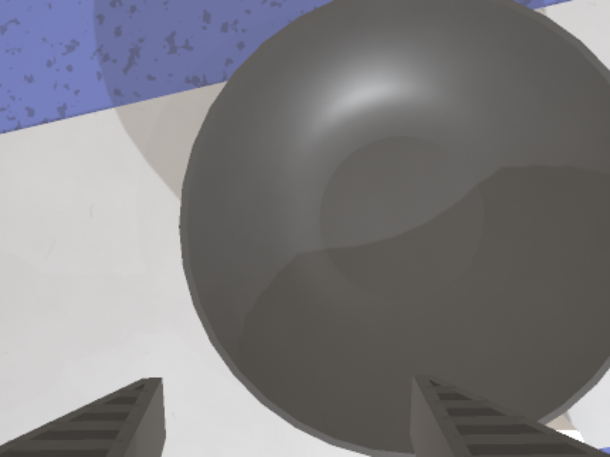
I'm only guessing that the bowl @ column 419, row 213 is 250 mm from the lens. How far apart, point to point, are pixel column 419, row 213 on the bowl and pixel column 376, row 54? 76 mm
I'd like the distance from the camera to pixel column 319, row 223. 303 mm
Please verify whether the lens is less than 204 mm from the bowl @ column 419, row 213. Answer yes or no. no
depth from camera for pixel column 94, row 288 314 mm
